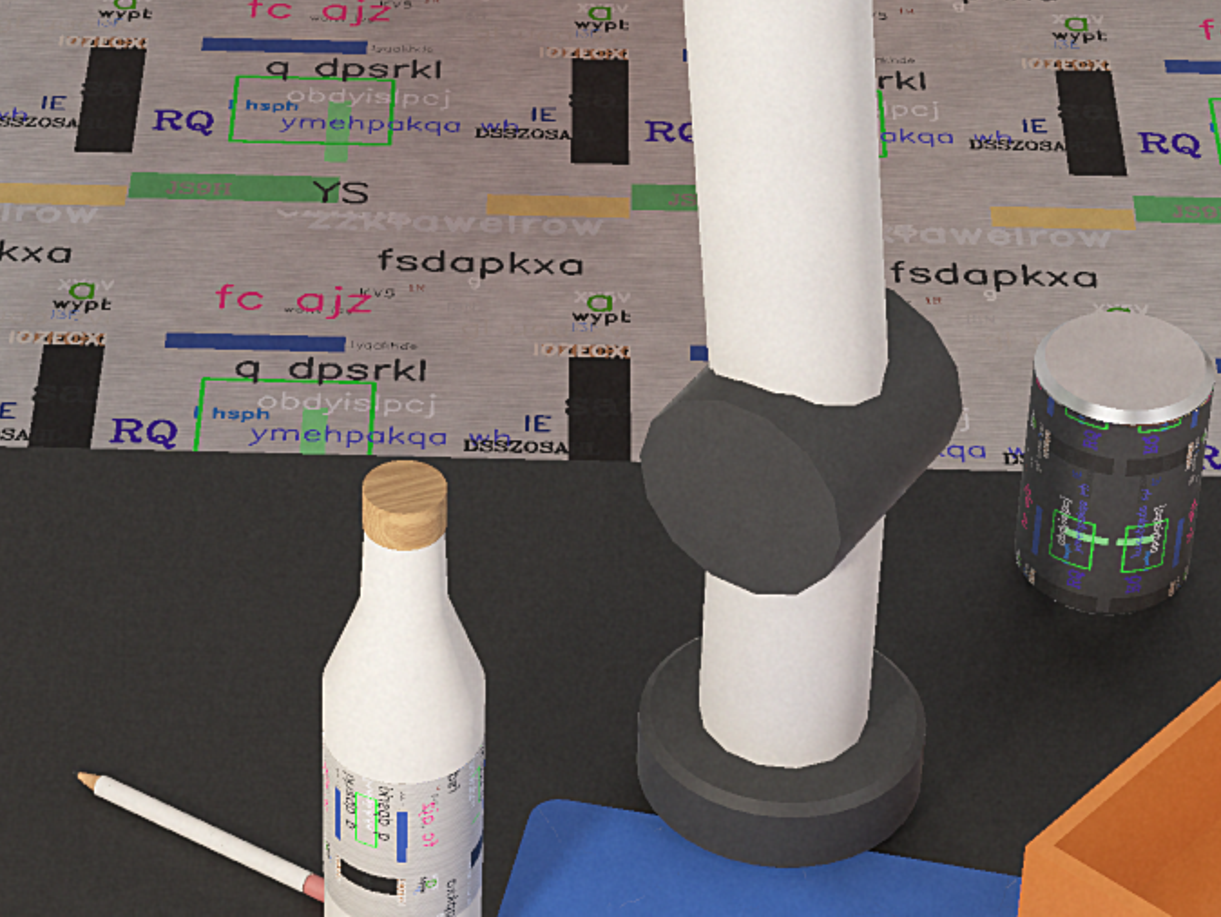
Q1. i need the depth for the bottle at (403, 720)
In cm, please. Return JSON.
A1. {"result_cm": 168}

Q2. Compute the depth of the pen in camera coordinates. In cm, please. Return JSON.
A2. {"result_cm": 183}

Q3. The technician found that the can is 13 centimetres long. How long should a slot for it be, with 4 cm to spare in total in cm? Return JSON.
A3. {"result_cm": 17}

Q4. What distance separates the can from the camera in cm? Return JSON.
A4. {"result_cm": 195}

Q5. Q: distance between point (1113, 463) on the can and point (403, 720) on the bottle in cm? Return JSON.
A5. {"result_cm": 38}

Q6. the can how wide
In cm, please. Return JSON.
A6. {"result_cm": 8}

